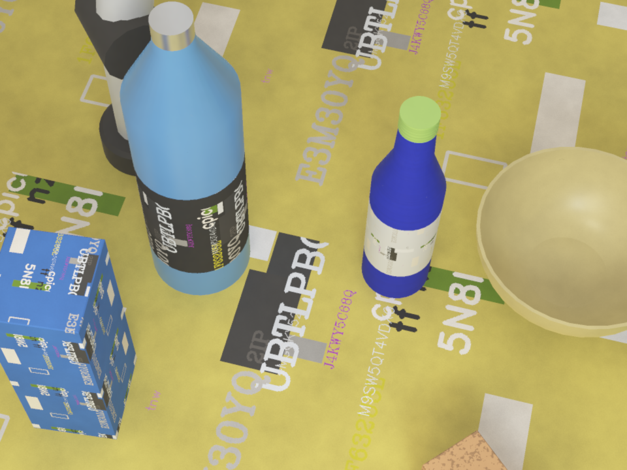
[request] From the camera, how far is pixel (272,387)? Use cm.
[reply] 95.8 centimetres
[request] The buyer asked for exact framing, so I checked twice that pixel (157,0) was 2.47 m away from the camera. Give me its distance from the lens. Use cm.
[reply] 247 centimetres
